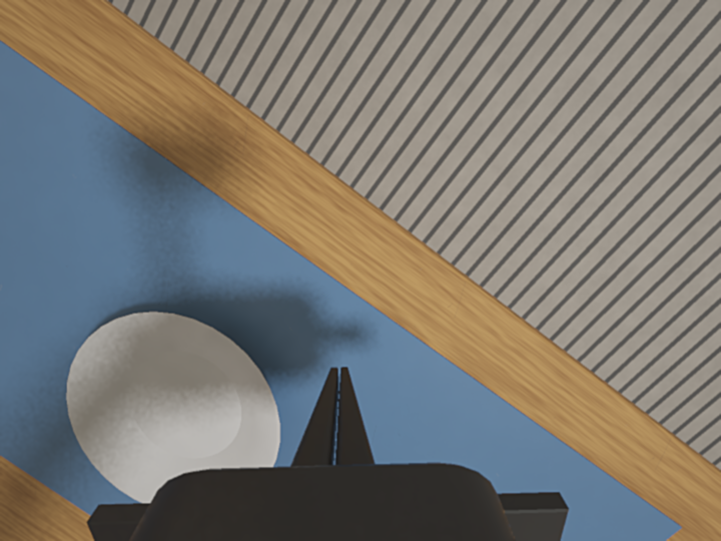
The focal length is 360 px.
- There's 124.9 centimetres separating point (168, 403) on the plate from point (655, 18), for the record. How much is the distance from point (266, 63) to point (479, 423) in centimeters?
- 104.6 cm
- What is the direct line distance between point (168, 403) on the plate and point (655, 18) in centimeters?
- 124.9 cm
